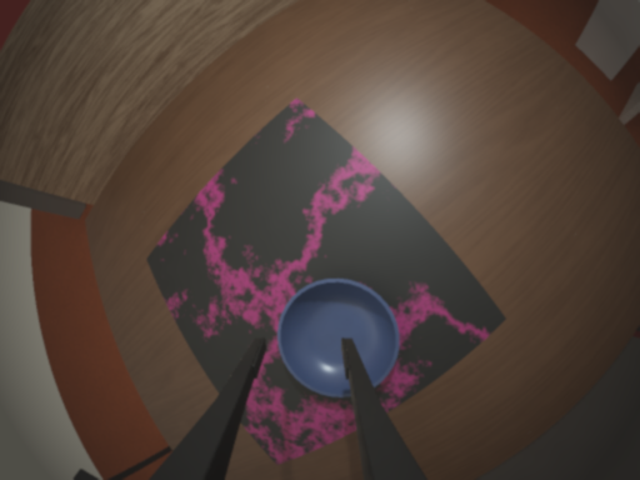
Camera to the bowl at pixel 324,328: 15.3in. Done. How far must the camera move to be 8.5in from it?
6.8in
